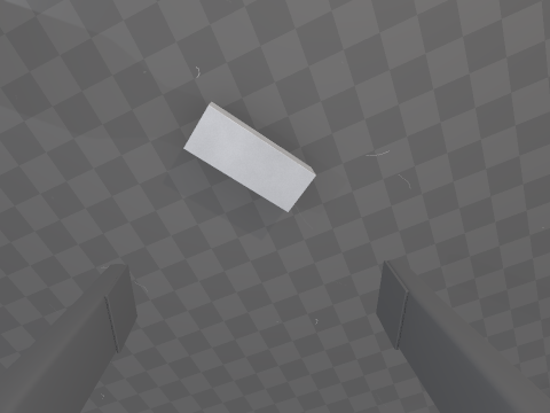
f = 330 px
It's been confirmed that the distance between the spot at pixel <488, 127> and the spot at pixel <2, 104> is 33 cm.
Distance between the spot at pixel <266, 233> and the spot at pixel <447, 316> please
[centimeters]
18.1 cm
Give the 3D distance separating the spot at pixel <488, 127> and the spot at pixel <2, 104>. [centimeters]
33 cm
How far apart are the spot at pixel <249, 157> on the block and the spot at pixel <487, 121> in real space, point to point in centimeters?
16.6 cm
